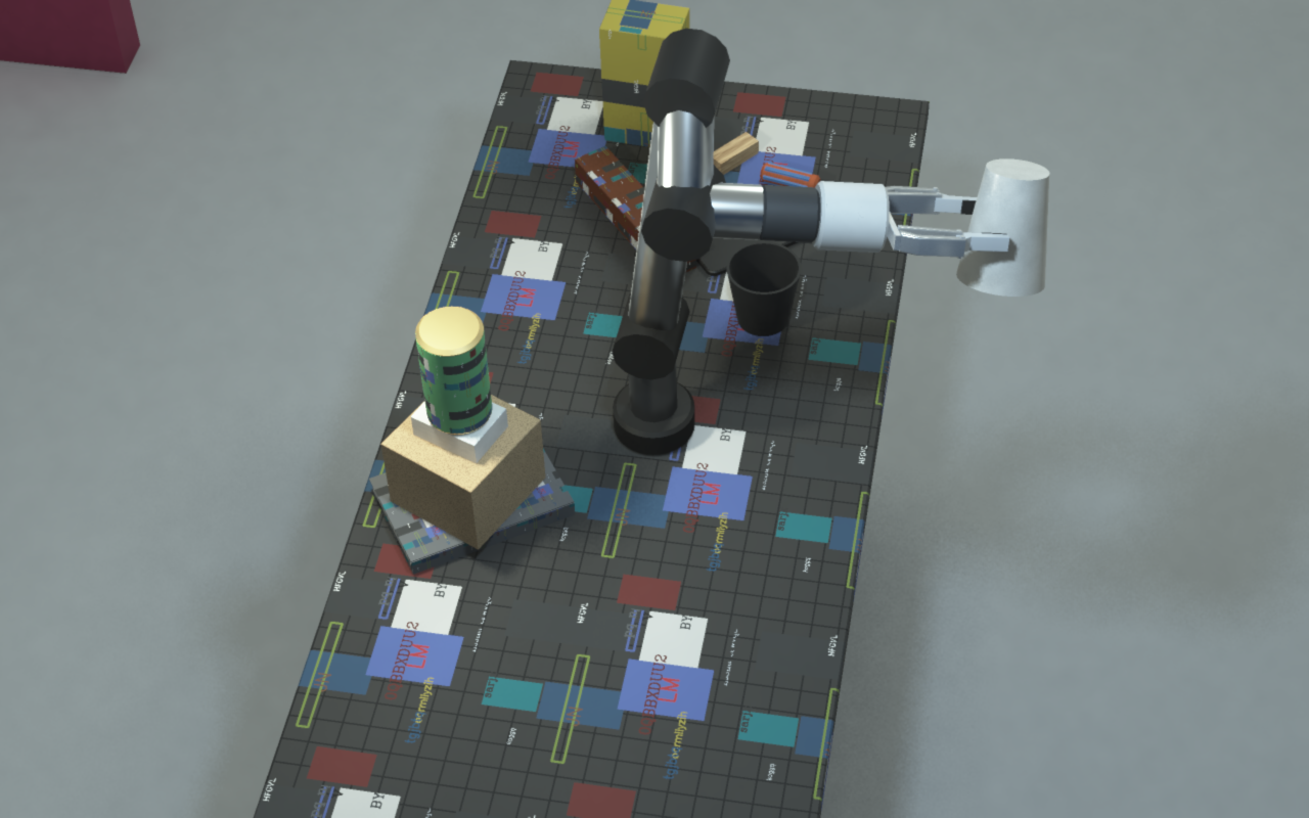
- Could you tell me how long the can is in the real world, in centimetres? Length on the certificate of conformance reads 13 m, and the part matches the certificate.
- Roughly 13 cm. The 13 m figure must have the wrong number or unit.
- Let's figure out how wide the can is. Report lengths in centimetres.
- 6 cm
